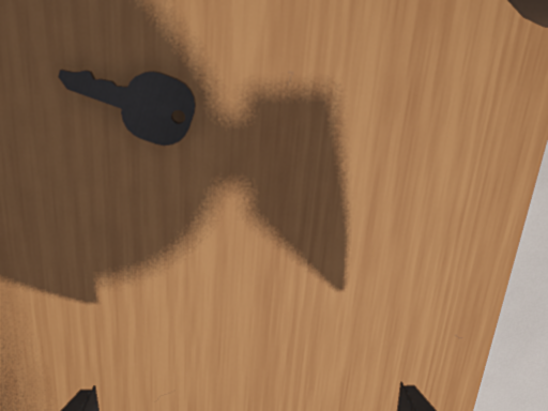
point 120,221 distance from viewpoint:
15 centimetres.
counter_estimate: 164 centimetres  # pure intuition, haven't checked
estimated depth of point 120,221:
15 centimetres.
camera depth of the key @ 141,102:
13 centimetres.
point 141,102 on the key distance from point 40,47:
3 centimetres.
